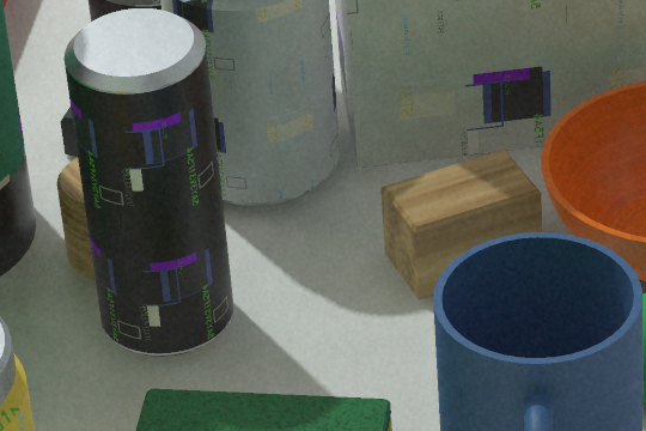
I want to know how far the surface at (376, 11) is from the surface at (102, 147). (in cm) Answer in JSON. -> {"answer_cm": 15.8}
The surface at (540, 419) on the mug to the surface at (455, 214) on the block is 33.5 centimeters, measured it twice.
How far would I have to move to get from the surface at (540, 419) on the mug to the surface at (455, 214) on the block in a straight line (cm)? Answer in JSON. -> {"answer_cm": 33.5}
